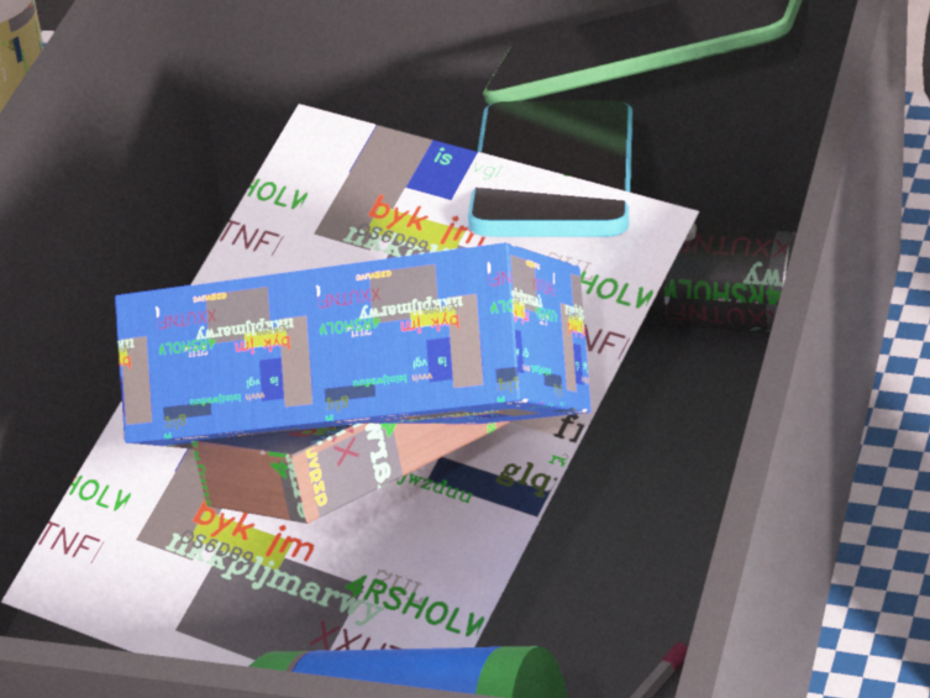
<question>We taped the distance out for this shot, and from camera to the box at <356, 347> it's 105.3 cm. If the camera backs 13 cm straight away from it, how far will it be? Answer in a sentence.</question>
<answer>That would be 118.3 cm.</answer>
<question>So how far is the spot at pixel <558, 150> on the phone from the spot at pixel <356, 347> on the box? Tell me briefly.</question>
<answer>Straight line: 28.3 cm.</answer>
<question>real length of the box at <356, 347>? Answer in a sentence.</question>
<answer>It's 19 cm long.</answer>
